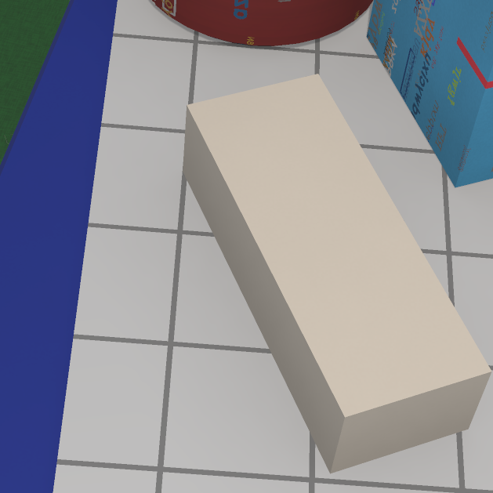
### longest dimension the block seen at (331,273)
around 4.5 inches

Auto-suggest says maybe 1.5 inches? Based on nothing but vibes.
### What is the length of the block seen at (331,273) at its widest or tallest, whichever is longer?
around 4.5 inches

